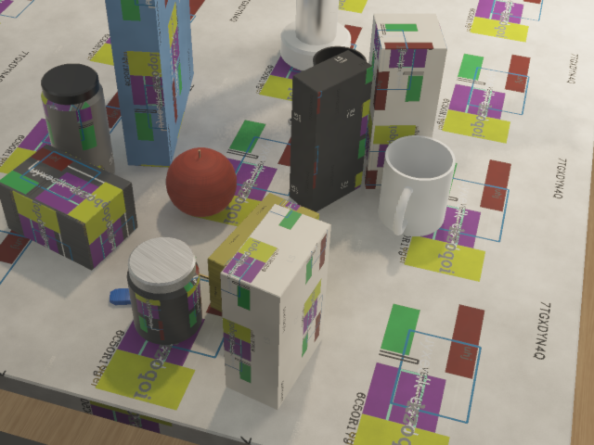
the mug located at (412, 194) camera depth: 97.7cm
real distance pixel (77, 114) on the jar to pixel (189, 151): 13.2cm
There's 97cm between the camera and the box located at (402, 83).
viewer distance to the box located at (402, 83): 97cm
